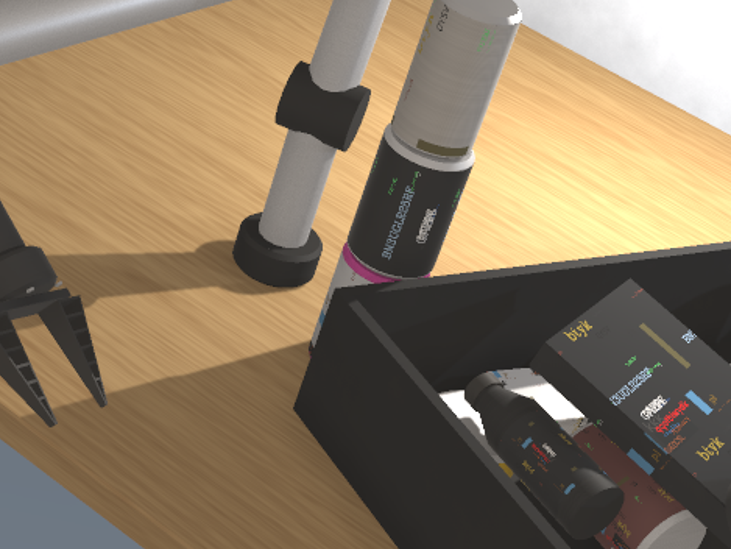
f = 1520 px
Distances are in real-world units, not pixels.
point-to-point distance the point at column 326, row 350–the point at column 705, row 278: 42.3 cm
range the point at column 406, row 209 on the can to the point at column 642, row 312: 21.5 cm
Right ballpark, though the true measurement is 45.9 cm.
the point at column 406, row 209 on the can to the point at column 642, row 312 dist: 45.9 cm
